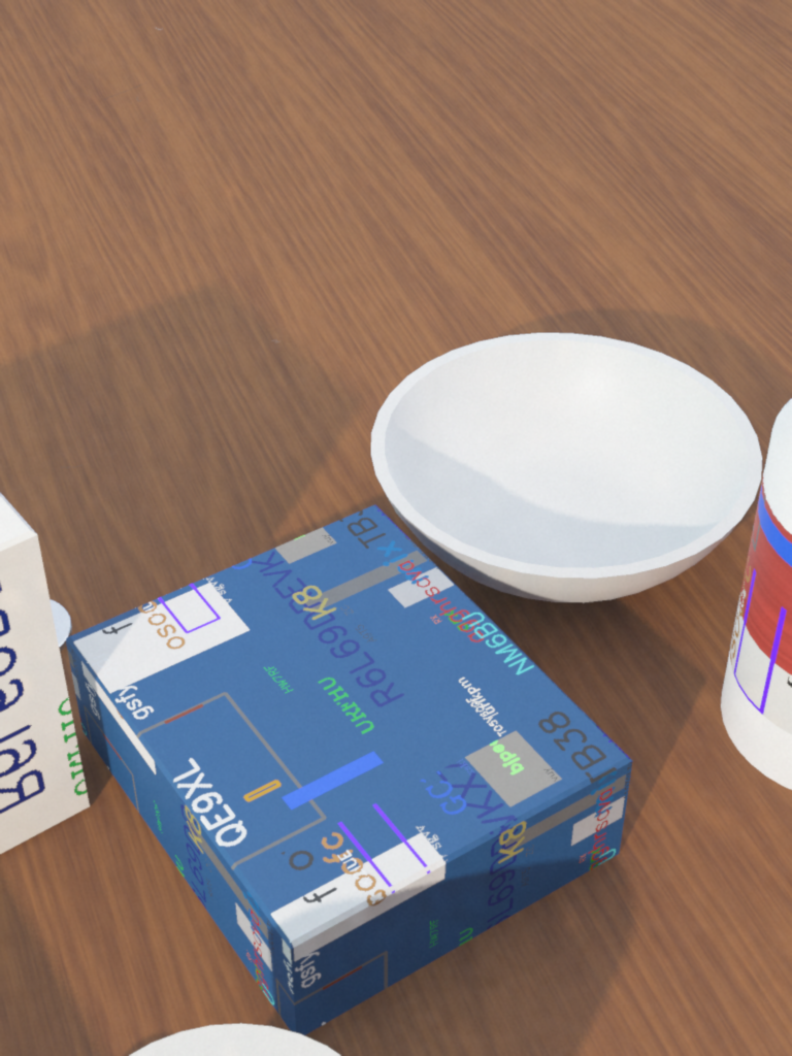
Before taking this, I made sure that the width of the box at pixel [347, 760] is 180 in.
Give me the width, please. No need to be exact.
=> I think there's been a mix-up: it looks like 3 in, not 180 in.
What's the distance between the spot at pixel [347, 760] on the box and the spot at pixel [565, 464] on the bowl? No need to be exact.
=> 5 in
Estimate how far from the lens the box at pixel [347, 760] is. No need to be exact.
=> 12 in
